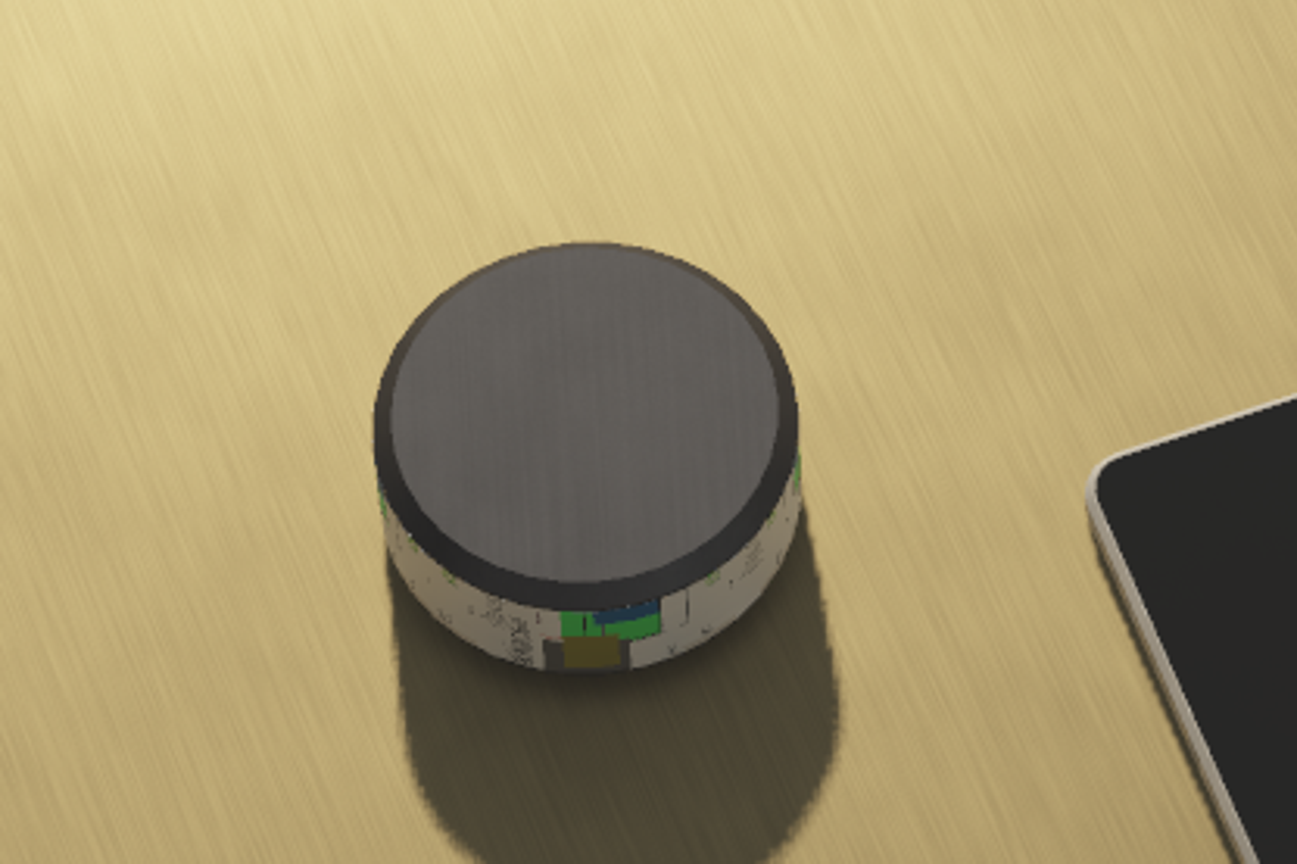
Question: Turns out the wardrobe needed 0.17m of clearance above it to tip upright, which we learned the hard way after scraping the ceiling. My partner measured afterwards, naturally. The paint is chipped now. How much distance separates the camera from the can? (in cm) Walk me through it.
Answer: Real span: about 8.4 cm
Edge pixels: (375, 458), (799, 458)
Span in the image = 799 - 375 = 424 px
Focal length: about 8450 px
Depth = focal length * real span / span in the image = 8450 * 8.4 / 424 = 167.4 cm
